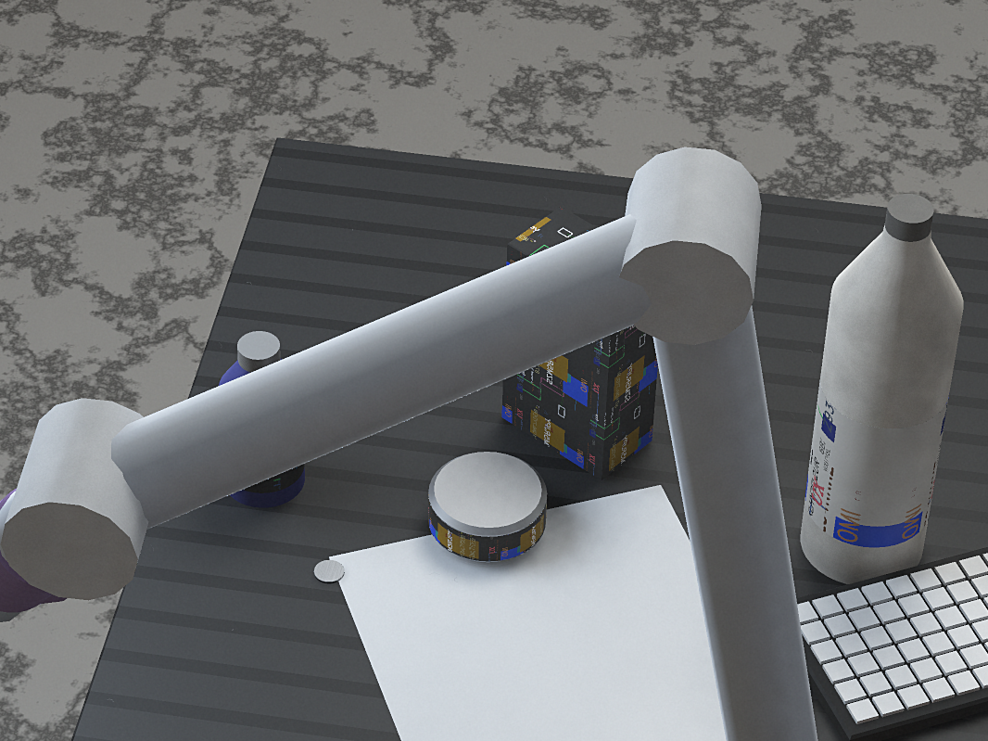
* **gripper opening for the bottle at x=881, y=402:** 0.09 m.
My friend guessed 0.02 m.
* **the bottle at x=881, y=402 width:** 0.09 m.
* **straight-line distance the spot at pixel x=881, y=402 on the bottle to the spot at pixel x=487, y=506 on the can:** 0.3 m.
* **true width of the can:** 0.08 m.
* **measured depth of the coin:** 2.17 m.
